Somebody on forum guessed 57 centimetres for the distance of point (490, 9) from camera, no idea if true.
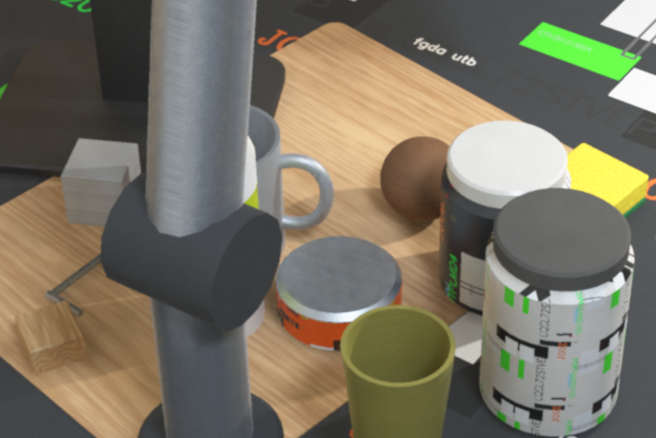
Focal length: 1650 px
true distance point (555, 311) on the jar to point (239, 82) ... 25 centimetres.
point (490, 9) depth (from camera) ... 142 centimetres.
